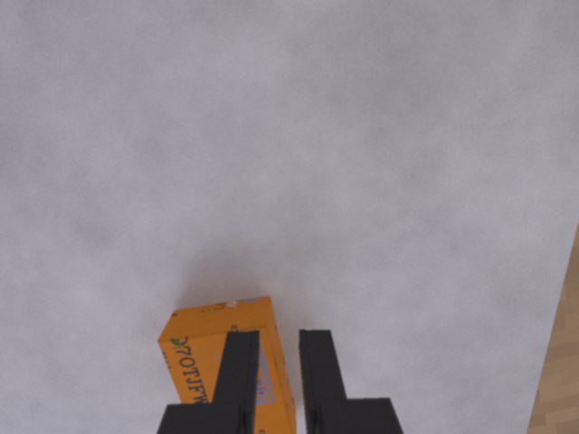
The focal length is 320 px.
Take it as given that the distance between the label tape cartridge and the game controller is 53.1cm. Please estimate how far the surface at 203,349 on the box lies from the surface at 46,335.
I'd say 8.4cm.
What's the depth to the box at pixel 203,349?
Maybe 12.9cm.
